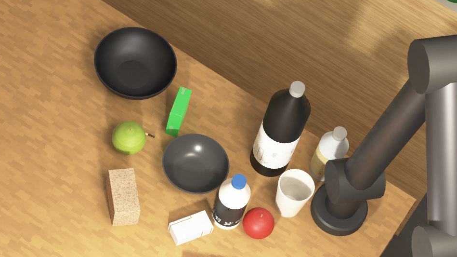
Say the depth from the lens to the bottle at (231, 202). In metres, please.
I'd estimate 2.73 m.
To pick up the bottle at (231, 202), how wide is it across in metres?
Close to 0.06 m.
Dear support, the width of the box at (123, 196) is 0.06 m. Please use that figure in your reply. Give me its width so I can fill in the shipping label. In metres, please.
That's given as 0.06 m.
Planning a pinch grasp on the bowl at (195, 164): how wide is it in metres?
0.14 m wide.
